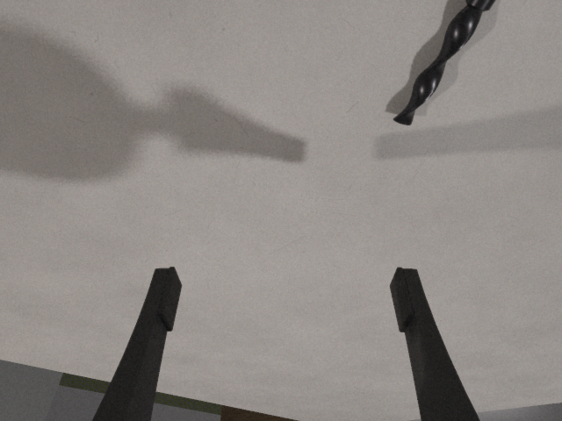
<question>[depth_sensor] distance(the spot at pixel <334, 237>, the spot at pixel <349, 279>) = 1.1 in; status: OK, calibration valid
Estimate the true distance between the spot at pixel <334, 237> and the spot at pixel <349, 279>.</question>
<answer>1.1 in</answer>
